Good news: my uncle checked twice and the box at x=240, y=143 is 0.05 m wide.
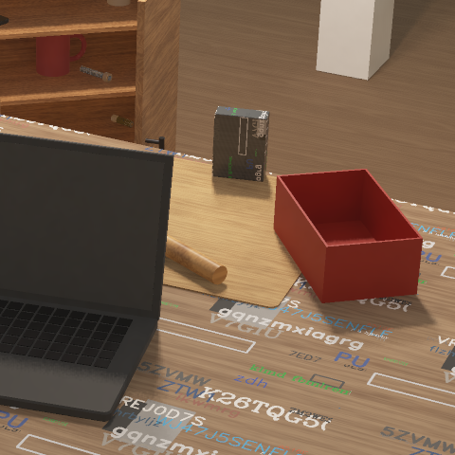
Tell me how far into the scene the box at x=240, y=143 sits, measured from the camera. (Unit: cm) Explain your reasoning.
True size ≈ 5.0 cm (as stated)
Endpoints: (213, 142), (266, 145)
Size in pixels = √((266 - 213)² + (145 - 142)²) = 53 px
Focal length ≈ 1710 px
Depth = focal length · true size / size in pixels = 1710 · 5.0 / 53 = 161.3 cm
